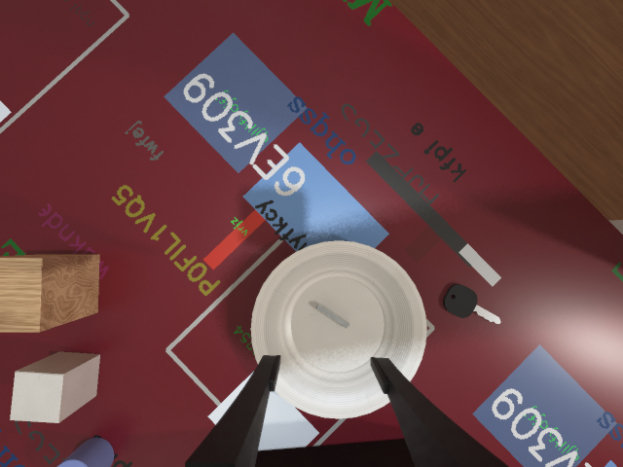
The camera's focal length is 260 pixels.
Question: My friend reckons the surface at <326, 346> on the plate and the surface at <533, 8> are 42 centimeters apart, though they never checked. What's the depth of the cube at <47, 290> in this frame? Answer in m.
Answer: 0.18 m

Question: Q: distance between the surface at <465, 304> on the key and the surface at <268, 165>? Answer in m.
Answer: 0.209 m

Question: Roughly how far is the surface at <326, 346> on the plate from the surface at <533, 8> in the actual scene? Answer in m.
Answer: 0.557 m

